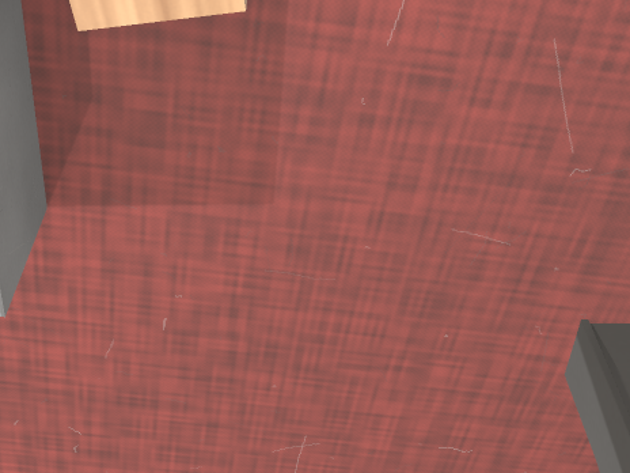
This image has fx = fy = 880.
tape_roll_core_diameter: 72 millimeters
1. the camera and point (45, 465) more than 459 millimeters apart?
nope
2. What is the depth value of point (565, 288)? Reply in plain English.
Point (565, 288) sits about 290 millimeters away.
